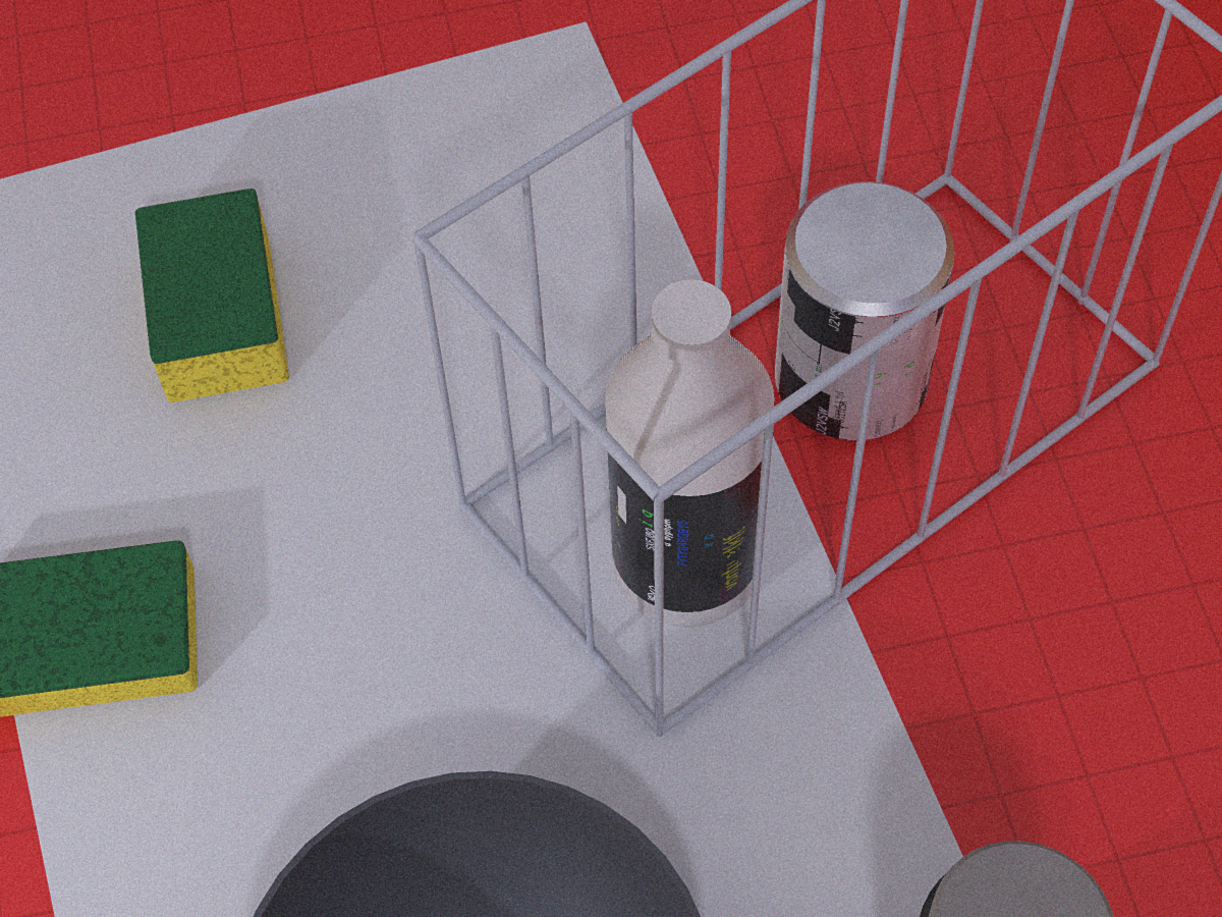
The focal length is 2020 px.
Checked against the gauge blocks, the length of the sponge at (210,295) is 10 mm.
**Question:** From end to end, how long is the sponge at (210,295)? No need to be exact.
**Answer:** Roughly 10 cm. The 10 mm figure must have the wrong number or unit.

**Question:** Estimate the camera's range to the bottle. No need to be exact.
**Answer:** 79 cm

